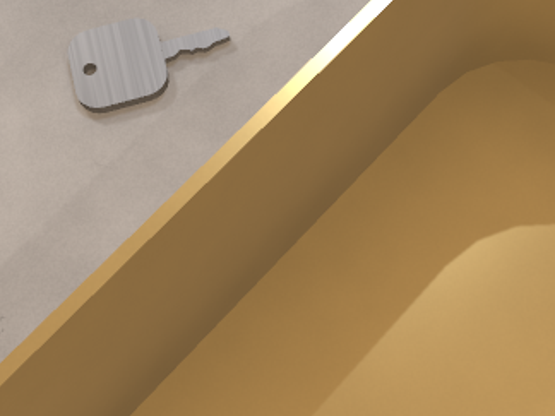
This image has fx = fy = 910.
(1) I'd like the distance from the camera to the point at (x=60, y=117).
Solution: roughly 25.5 centimeters
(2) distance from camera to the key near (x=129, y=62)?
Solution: roughly 25.7 centimeters
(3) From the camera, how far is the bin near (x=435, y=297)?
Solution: roughly 22.7 centimeters
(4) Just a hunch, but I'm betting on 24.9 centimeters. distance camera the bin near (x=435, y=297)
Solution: roughly 22.7 centimeters
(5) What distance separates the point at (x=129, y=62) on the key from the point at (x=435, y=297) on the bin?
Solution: roughly 10.7 centimeters
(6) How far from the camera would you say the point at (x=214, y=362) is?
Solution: roughly 22.4 centimeters
